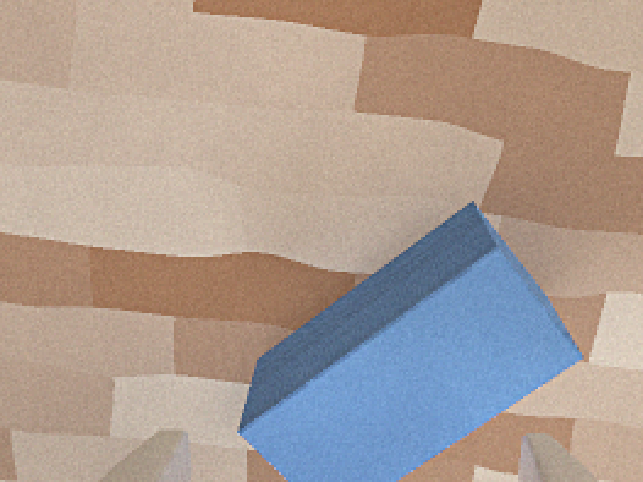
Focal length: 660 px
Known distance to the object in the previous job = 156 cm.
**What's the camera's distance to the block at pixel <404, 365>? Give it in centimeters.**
15.8

